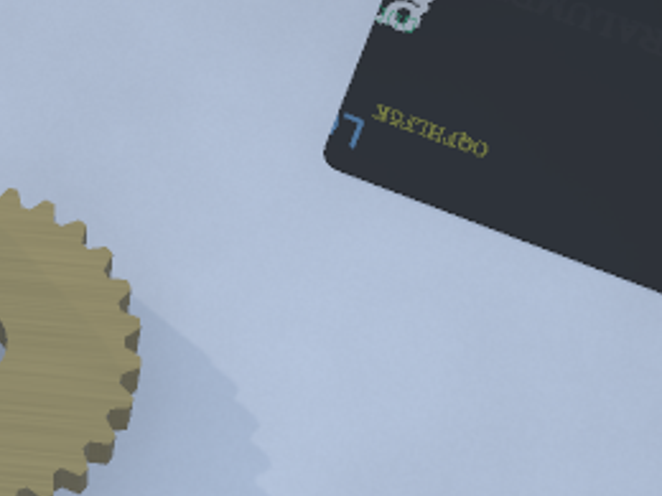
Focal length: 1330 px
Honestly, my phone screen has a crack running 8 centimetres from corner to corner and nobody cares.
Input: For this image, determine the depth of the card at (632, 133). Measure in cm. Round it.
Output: Maybe 23 centimetres.
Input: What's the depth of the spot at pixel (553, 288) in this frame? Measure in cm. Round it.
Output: It's about 22 centimetres away.
